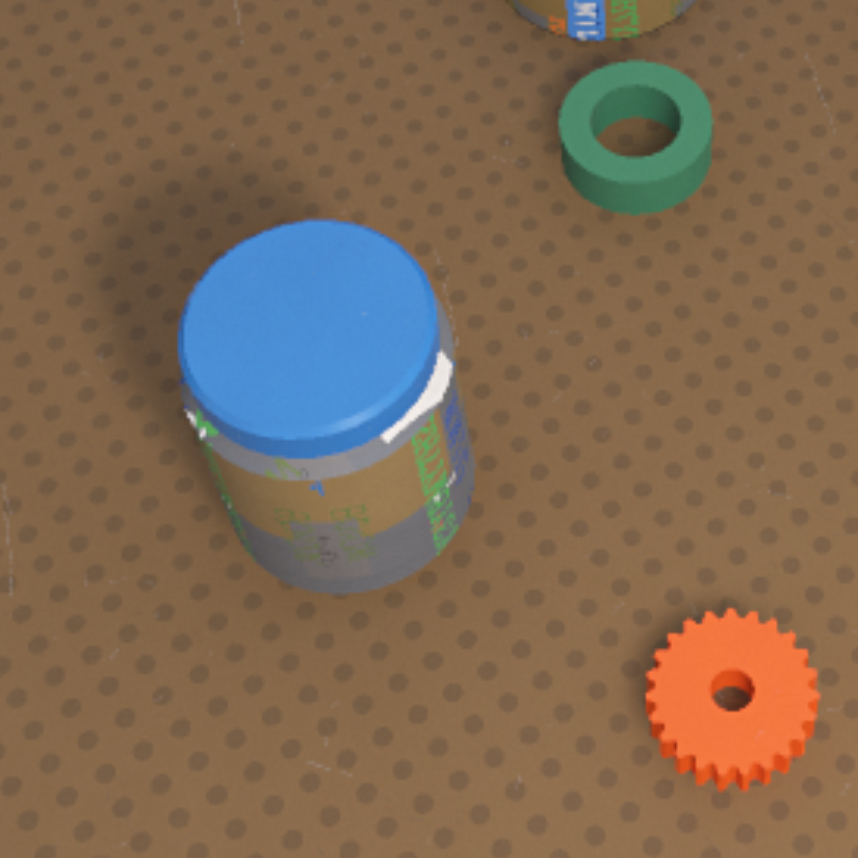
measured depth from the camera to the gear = 58cm
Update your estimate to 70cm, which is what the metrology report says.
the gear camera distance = 70cm
